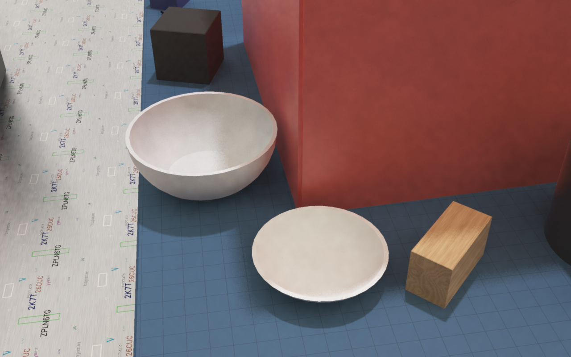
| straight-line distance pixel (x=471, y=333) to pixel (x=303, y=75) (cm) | 19.3 |
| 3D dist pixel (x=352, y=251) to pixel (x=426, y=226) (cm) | 6.5 |
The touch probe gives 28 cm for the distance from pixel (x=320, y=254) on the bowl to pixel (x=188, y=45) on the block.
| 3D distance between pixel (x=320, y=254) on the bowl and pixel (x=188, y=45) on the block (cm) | 28 |
